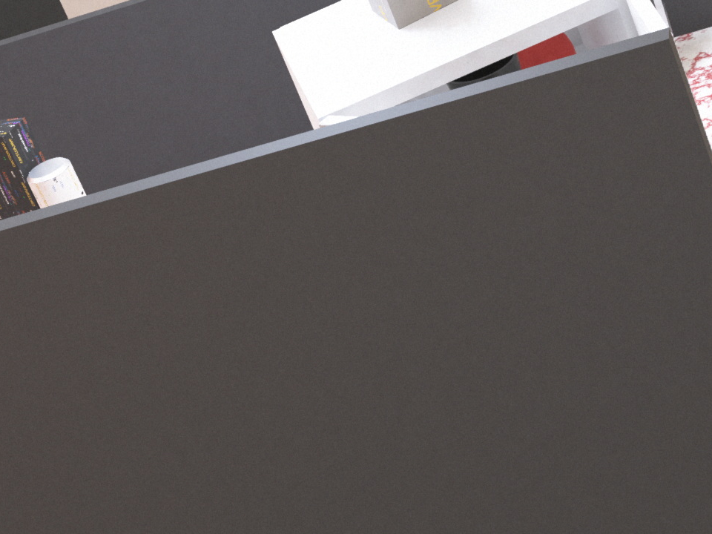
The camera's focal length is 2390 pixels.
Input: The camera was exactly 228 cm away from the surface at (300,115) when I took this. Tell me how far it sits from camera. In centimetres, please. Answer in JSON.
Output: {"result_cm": 228}
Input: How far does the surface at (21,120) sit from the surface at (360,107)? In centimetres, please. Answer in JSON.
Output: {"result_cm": 59}
